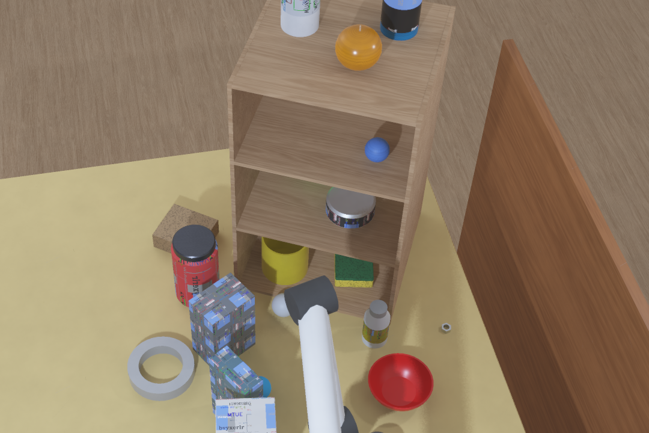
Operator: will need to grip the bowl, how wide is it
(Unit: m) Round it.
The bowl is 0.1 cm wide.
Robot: It looks closer to 0.1 m, so I'd double-check that 0.1 cm.
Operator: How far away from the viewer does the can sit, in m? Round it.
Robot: Somewhere near 1.8 m.
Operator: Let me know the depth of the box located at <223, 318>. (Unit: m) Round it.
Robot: Depth: 1.8 m.
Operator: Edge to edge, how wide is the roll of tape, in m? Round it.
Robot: That'd be about 0.1 m.
